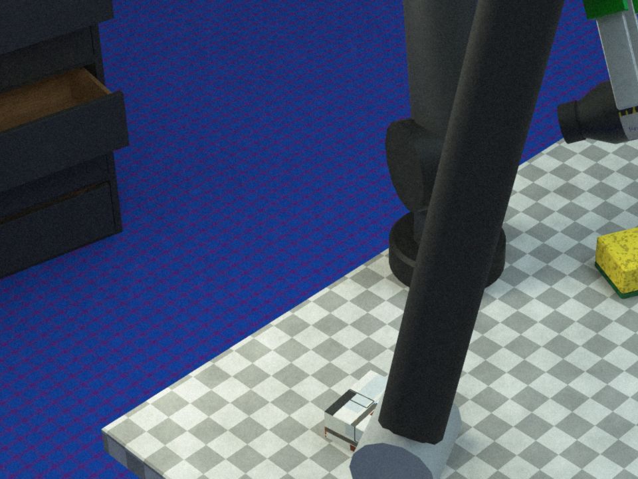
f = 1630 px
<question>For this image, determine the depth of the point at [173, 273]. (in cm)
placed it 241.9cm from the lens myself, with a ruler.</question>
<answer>241.9cm.</answer>
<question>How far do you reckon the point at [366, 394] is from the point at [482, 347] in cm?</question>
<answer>Approx. 12.1cm.</answer>
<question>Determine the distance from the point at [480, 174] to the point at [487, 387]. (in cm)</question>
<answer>Approx. 36cm.</answer>
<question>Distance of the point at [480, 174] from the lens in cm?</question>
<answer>Approx. 85.8cm.</answer>
